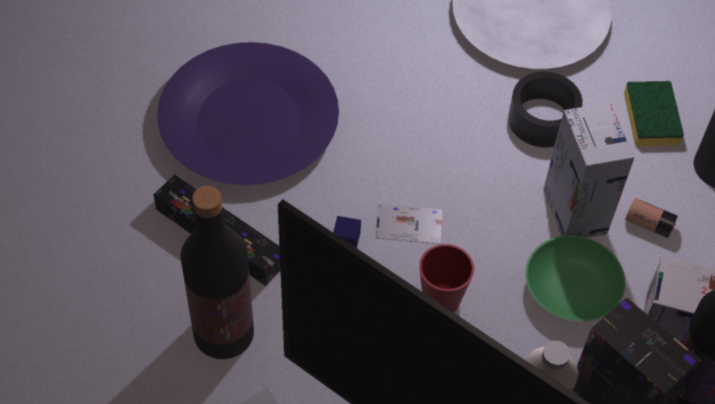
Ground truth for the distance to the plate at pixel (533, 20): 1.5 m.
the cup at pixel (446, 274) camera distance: 1.28 m.
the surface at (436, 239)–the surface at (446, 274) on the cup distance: 0.06 m.
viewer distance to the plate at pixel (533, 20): 1.5 m.
